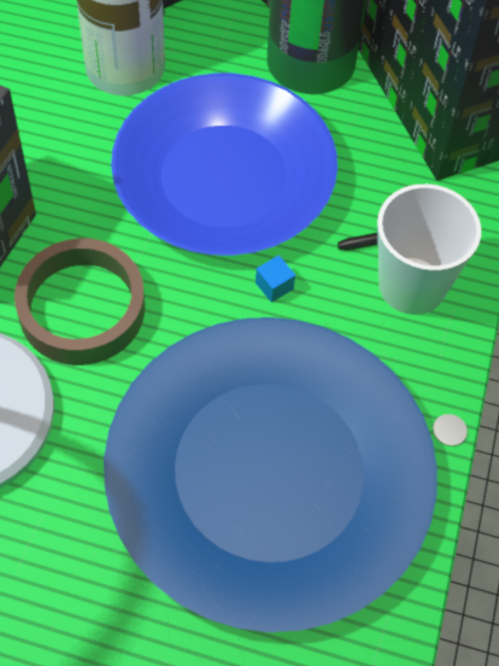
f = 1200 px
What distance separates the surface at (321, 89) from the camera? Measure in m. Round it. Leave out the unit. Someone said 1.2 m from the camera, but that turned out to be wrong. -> 0.98
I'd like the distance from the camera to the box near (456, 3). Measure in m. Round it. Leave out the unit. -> 0.81
